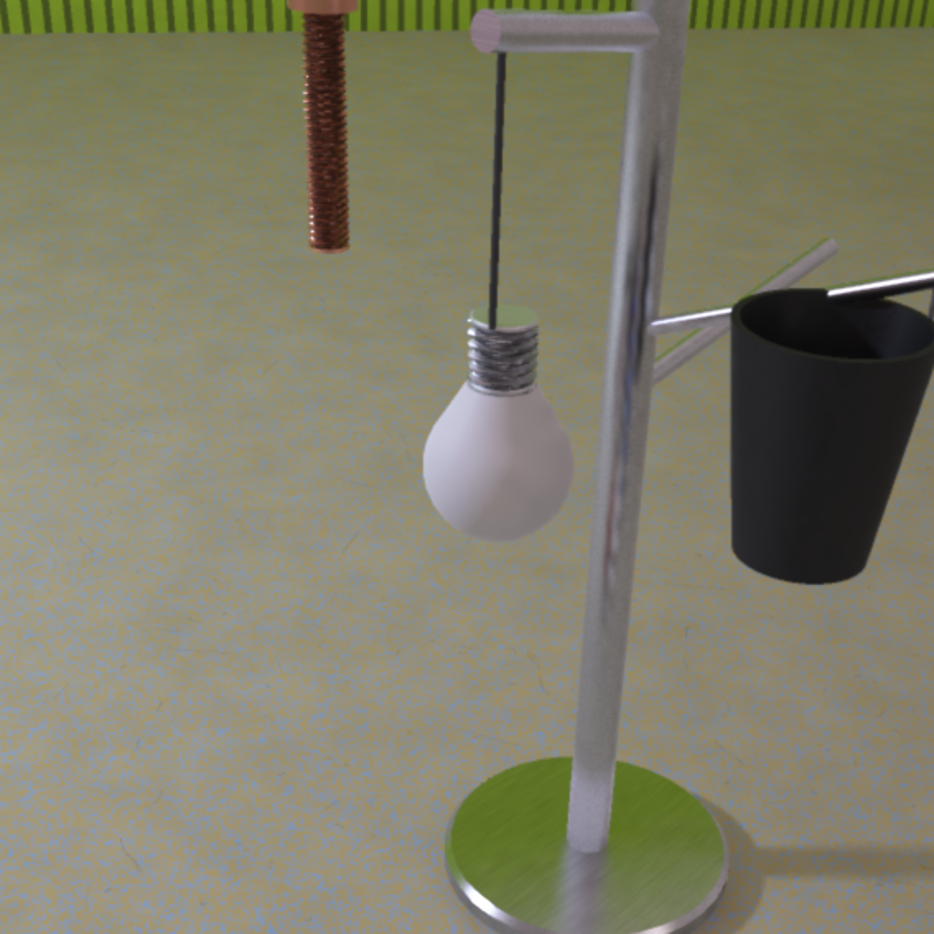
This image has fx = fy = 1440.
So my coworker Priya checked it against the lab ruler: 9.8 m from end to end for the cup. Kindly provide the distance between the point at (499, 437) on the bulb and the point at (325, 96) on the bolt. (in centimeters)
22.6 centimeters
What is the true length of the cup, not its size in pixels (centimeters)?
Roughly 9.8 centimeters. The 9.8 m figure must have the wrong number or unit.
